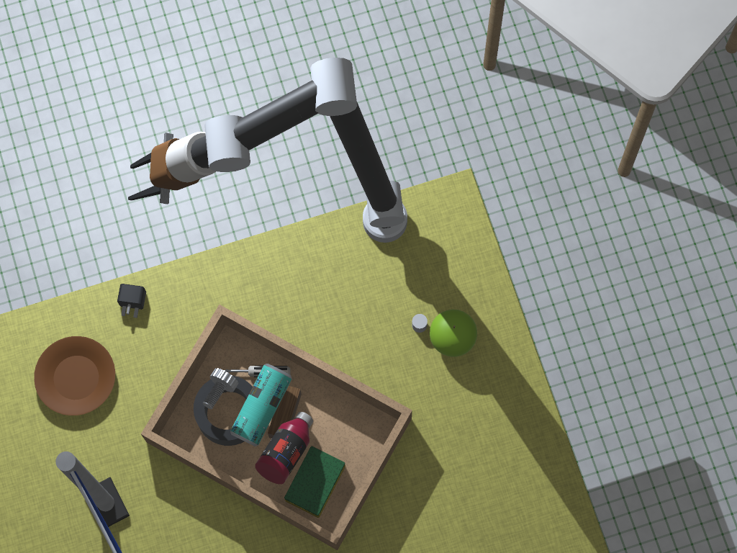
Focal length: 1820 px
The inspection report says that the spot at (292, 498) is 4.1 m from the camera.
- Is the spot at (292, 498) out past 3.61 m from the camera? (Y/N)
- Y
